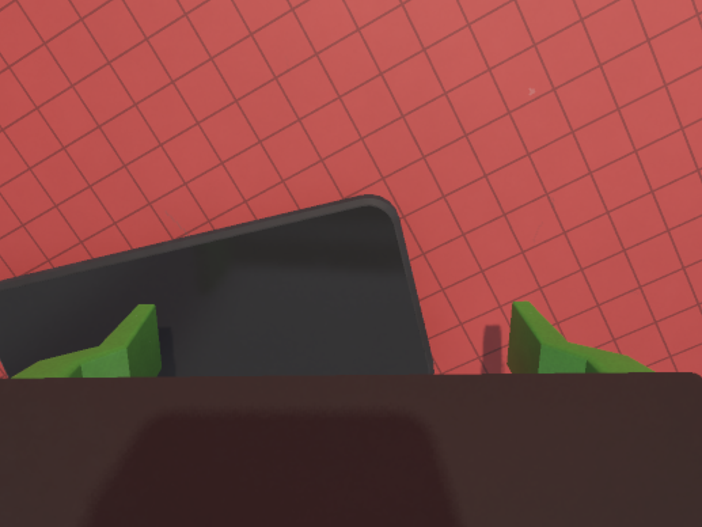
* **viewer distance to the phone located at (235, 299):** 18.9 centimeters
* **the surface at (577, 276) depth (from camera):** 19 centimeters
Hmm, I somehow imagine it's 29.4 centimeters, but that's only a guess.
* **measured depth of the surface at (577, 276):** 19 centimeters
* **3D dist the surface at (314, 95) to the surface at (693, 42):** 10.6 centimeters
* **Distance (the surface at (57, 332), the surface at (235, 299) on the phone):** 6.1 centimeters
